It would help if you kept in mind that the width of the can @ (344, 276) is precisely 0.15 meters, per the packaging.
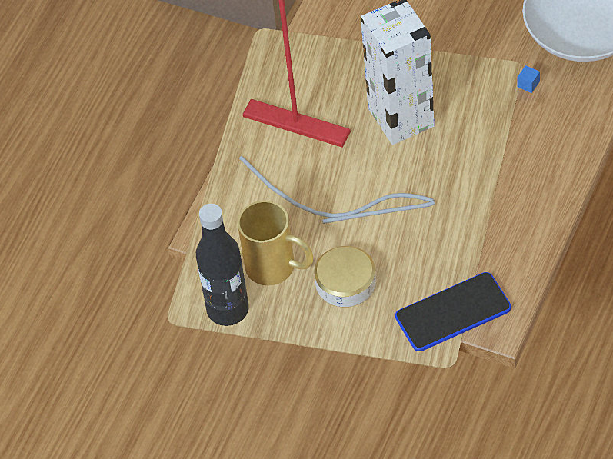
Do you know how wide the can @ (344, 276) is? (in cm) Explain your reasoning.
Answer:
Physical size ≈ 15.0 cm (from the question)
There's nothing to calculate: the width is 15.0 cm.
